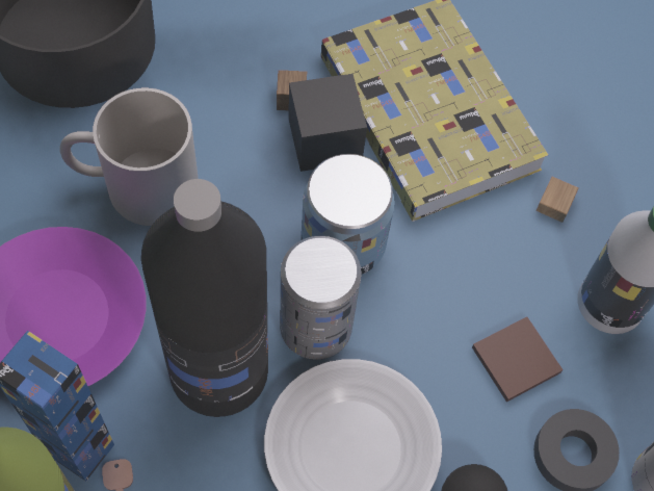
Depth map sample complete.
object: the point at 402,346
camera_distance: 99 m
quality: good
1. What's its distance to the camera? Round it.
99 m can't be right. It looks like about 99 cm.
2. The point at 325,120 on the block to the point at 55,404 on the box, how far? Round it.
39 cm
